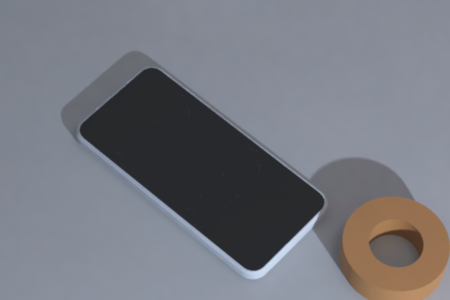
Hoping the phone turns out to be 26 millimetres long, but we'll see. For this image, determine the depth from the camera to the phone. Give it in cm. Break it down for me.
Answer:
True span: about 15.1 cm
Edges: (111, 95), (294, 244)
Span in the image = sqrt((294 - 111)^2 + (244 - 95)^2) = 236 px
Focal length: about 1620 px
Depth = focal length * true span / span in the image = 1620 * 15.1 / 236 = 103.7 cm
